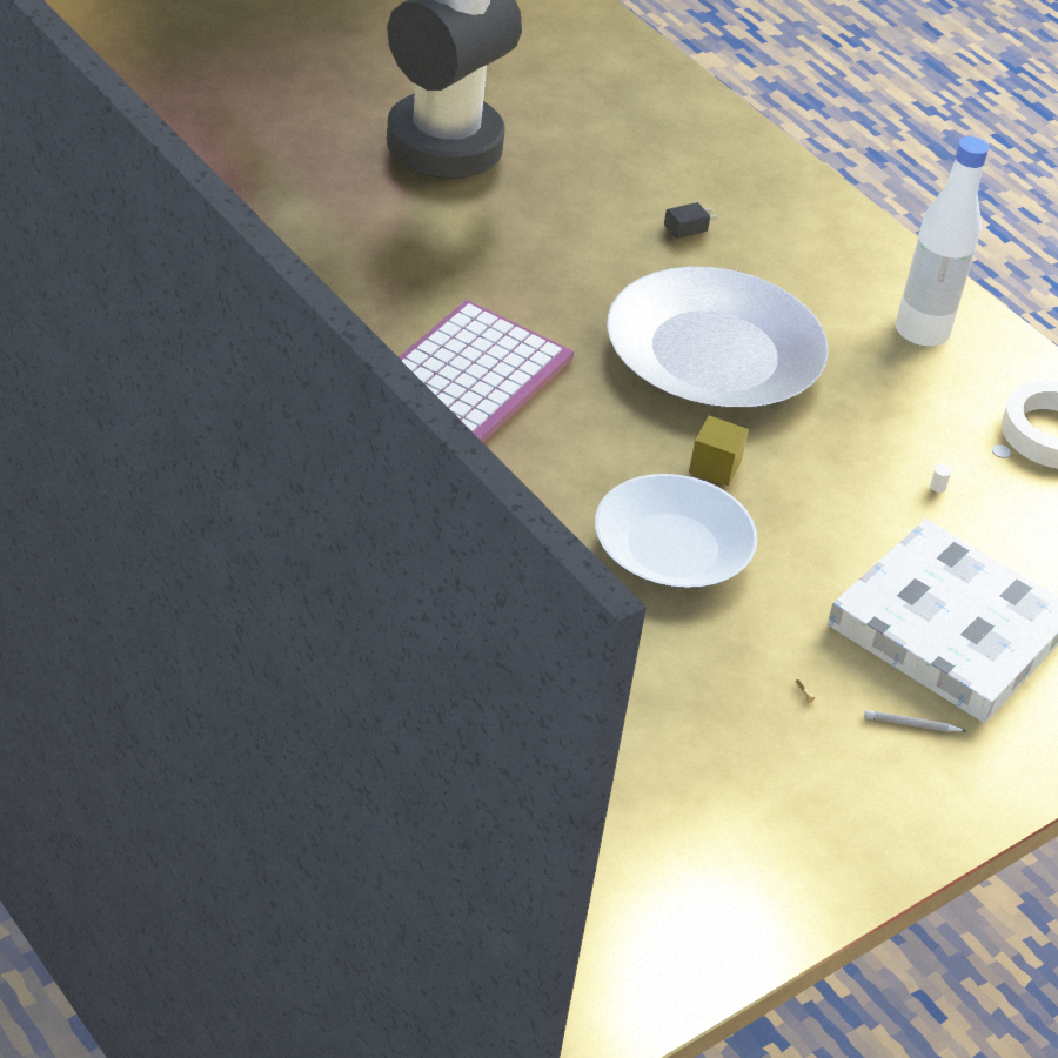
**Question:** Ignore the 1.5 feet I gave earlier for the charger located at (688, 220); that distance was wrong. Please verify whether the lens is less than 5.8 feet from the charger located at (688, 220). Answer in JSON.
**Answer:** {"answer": false}

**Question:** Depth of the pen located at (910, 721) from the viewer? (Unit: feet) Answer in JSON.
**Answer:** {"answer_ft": 6.4}

